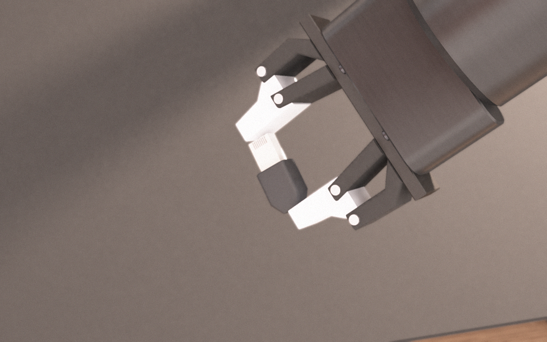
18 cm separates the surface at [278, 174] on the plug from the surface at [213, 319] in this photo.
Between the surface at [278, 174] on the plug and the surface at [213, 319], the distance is 18 cm.
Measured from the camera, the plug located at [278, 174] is 28 cm away.
